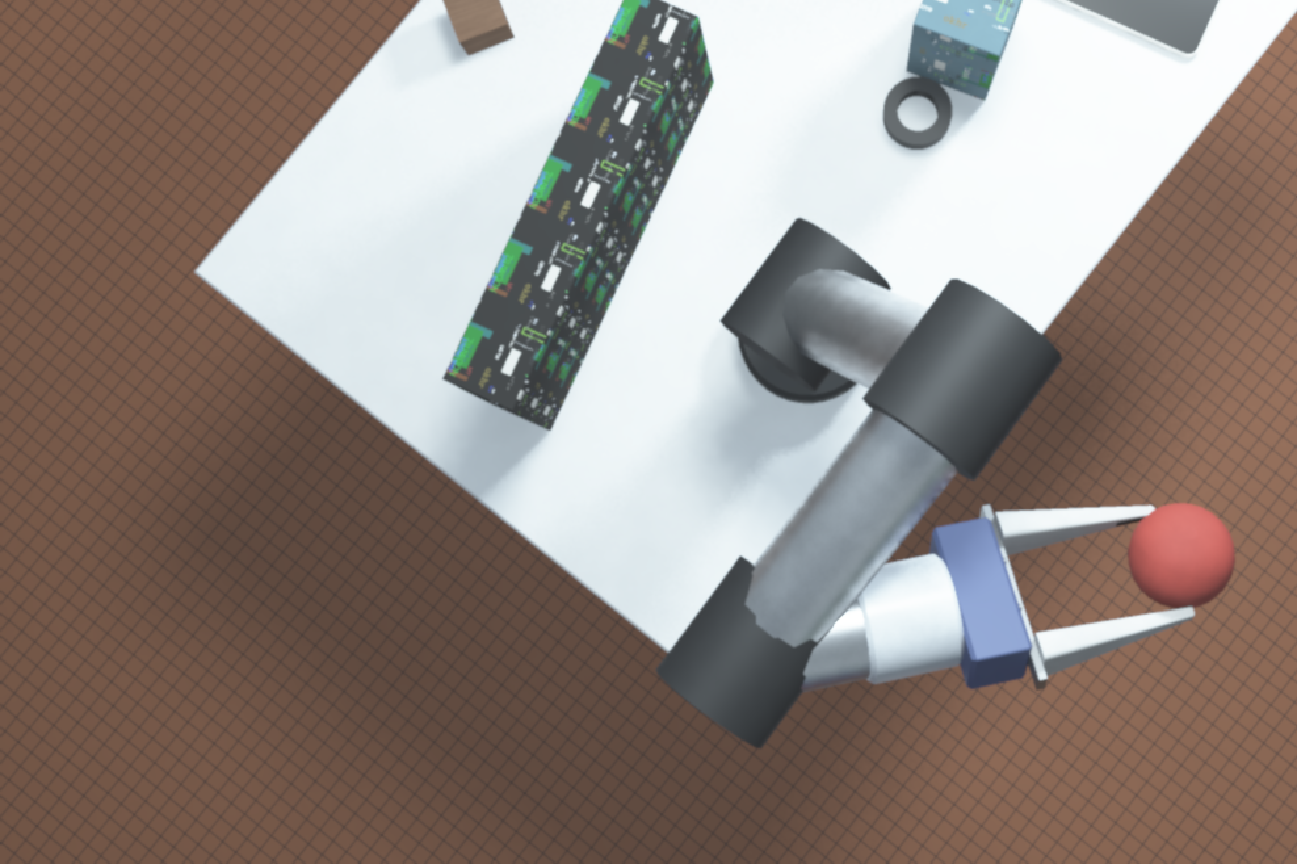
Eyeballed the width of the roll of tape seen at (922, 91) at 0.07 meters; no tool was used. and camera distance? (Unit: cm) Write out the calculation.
True span ≈ 5.3 cm
Endpoints: (883, 107), (950, 118)
Apparent span = √((950 − 883)² + (118 − 107)²) = 68 px
Focal length ≈ 1980 px
Depth = focal length × true span / apparent span = 1980 × 5.3 / 68 = 154.3 cm
